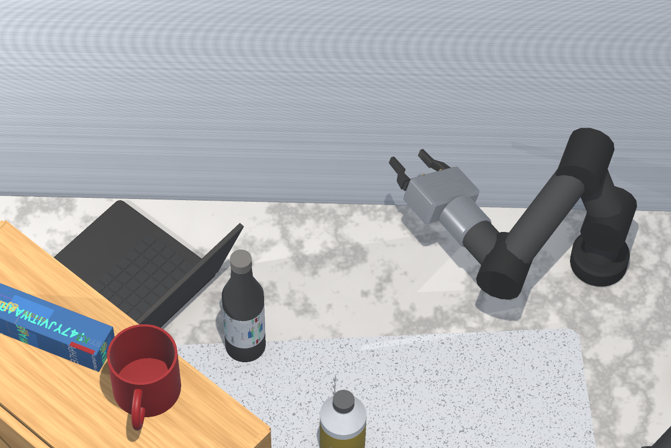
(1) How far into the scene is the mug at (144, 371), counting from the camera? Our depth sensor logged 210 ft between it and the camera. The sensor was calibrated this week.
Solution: That 210 ft doesn't fit this picture. I'd estimate 7.3 ft.
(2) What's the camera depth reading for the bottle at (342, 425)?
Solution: 8.4 ft
